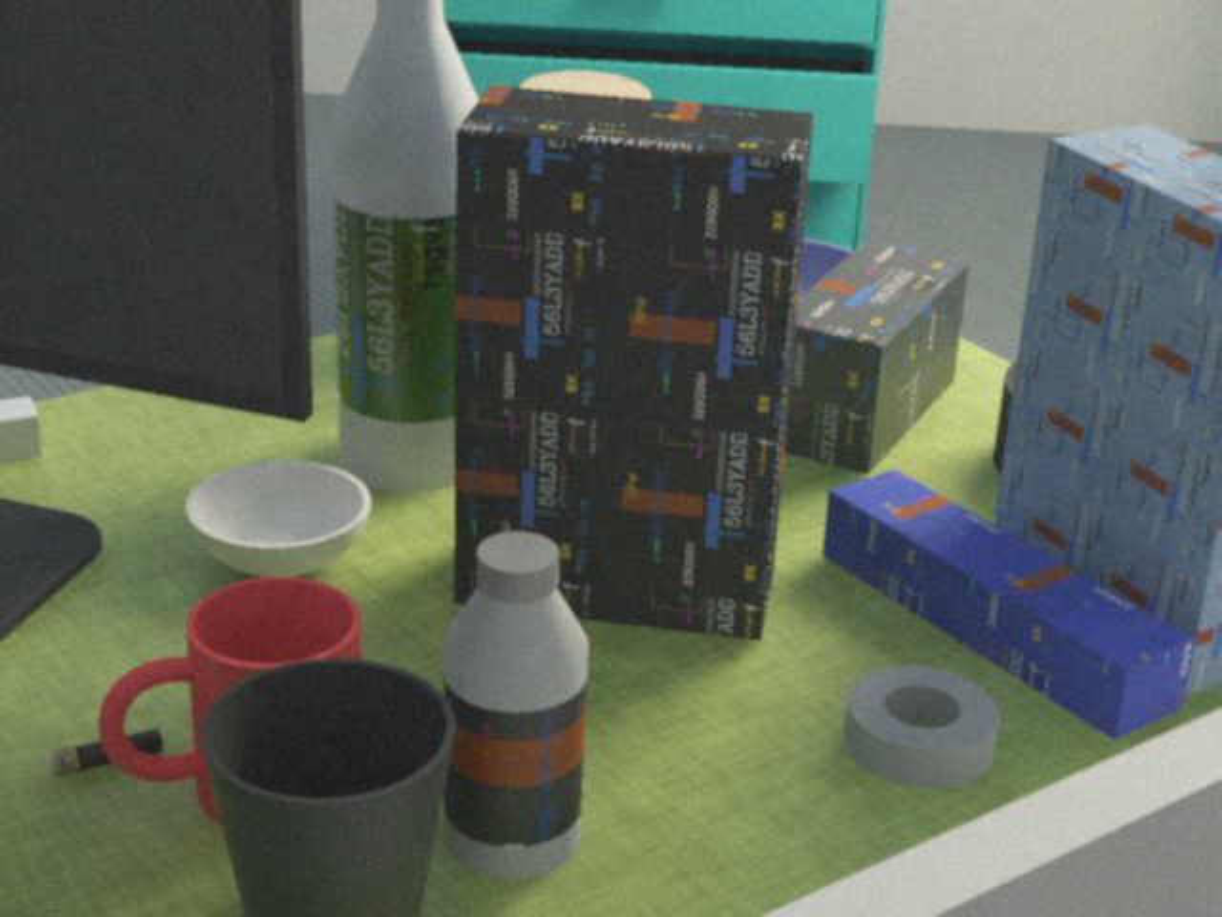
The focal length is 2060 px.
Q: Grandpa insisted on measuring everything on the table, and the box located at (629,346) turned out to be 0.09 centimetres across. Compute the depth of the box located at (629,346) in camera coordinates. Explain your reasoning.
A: 0.09 centimetres can't be right, so I'll go by the picture.
Physical size ≈ 14.7 cm
Edge pixels: (455, 347), (790, 376)
Size in pixels = √((790 - 455)² + (376 - 347)²) = 336 px
Depth = focal length × physical size / size in pixels = 2060 × 14.7 / 336 = 90.1 cm
